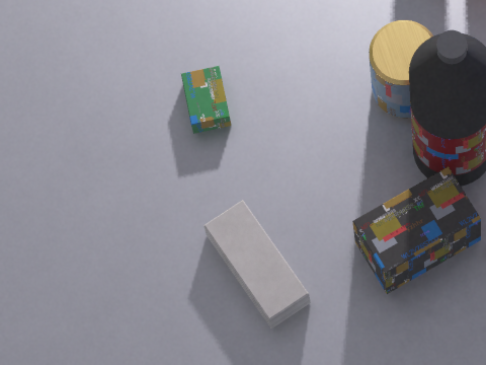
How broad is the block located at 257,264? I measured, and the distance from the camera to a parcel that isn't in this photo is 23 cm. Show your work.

Depth ≈ 295.5 cm
Edge pixels: (236, 278), (277, 249)
Apparent size = √((277 - 236)² + (278 - 249)²) = 50 px
Focal length ≈ 2800 px
Physical size = depth × apparent size / focal length = 295.5 × 50 / 2800 = 5.3 cm
